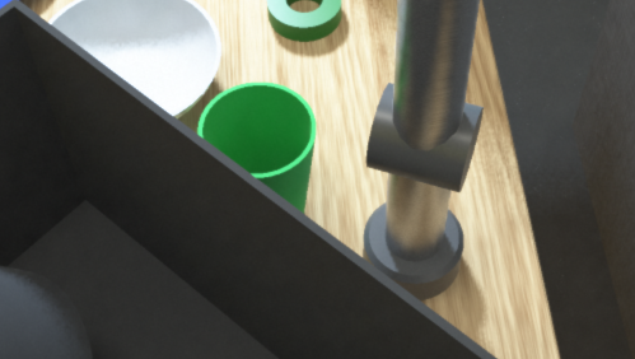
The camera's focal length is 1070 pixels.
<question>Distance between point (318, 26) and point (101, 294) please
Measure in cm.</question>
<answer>About 28.6 centimeters.</answer>
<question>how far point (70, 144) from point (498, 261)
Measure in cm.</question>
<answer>Around 31.9 centimeters, point to point.</answer>
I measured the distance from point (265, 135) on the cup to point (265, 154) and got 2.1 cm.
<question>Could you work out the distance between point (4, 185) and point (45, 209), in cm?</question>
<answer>I get 5.7 centimeters.</answer>
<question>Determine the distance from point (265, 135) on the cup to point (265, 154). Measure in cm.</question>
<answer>It comes to 2.1 centimeters.</answer>
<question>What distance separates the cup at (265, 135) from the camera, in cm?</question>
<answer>It's 76.1 centimeters away.</answer>
